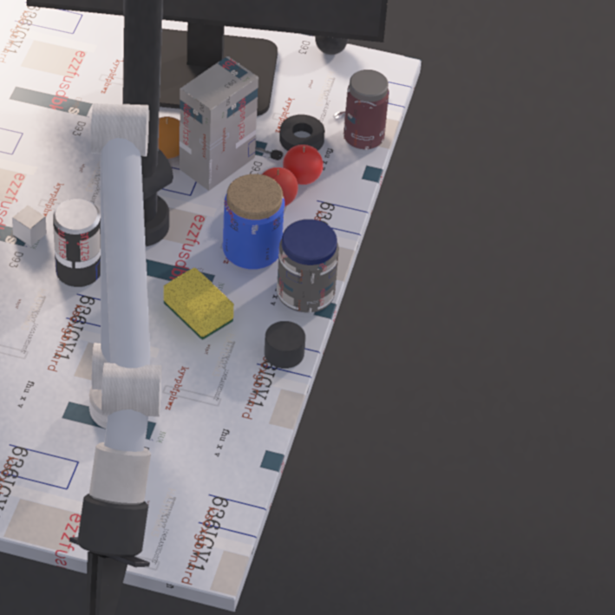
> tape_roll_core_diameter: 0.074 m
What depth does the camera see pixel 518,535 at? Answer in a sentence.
It's roughly 3.7 m from the lens.
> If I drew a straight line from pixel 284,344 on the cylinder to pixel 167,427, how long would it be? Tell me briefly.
0.2 m
